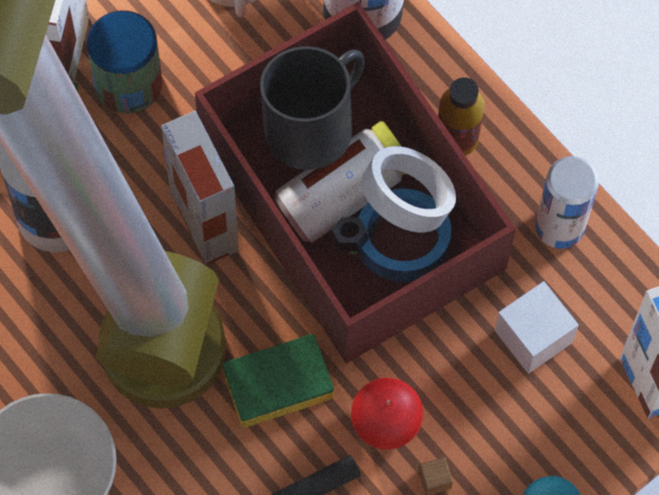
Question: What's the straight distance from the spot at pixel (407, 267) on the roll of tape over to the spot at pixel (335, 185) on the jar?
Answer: Roughly 0.11 m.

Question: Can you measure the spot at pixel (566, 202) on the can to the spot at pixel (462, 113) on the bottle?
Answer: Roughly 0.15 m.

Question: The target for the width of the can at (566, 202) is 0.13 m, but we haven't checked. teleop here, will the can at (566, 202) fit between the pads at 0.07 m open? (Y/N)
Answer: Y.

